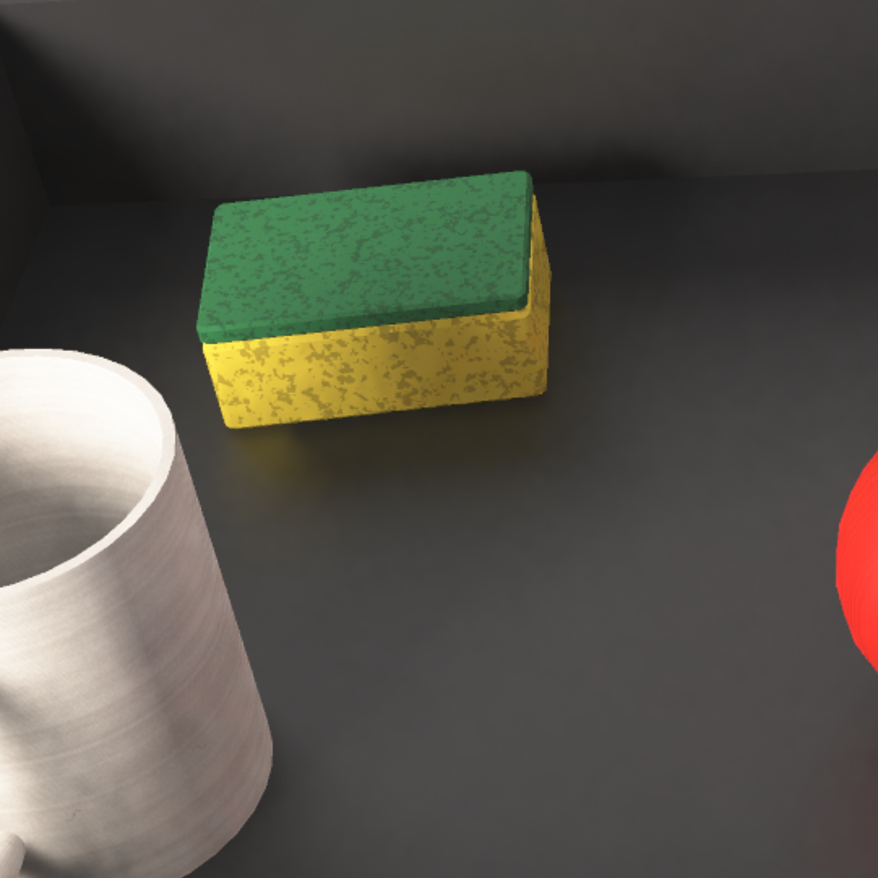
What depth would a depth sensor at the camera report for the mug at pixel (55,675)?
79 cm.

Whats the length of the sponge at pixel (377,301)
10 cm.

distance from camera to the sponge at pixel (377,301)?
95 cm.

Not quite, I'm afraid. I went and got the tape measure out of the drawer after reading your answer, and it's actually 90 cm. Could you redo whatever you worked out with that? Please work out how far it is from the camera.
90 cm.

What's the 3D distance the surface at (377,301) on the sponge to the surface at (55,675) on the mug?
18 cm.

